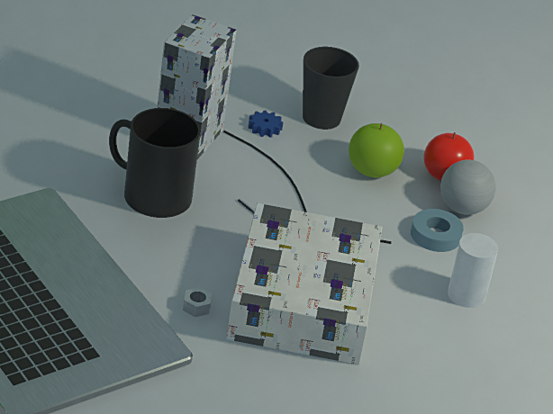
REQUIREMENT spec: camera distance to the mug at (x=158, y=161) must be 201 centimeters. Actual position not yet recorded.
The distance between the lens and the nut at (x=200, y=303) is 214 centimeters.
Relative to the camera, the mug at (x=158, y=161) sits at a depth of 224 centimeters.
